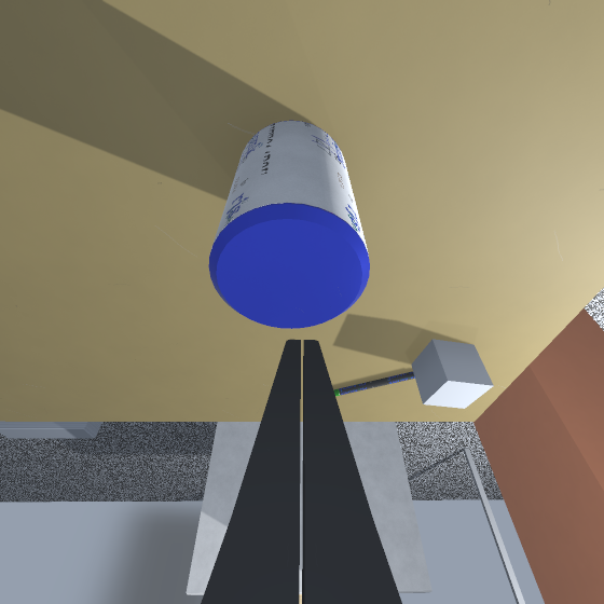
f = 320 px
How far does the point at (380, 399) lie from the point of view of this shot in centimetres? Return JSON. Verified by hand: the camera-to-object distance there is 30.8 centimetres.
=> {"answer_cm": 30.8}
